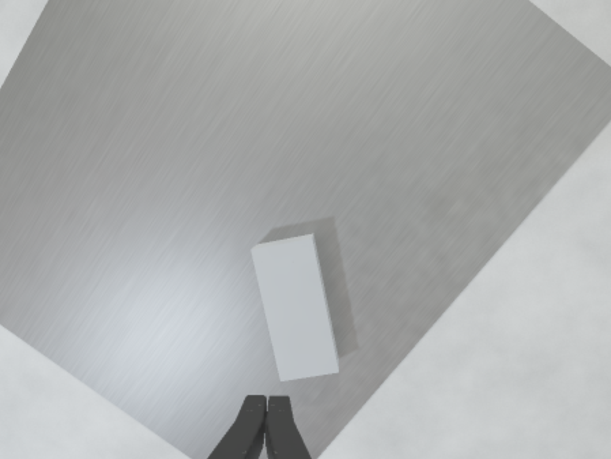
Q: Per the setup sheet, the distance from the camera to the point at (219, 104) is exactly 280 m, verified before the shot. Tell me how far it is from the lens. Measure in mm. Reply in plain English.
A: That 280 m doesn't fit this picture. I'd estimate 284mm.
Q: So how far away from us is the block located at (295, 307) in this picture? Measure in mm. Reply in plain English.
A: Maybe 276mm.
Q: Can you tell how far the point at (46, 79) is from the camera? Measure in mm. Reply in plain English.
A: 290mm.
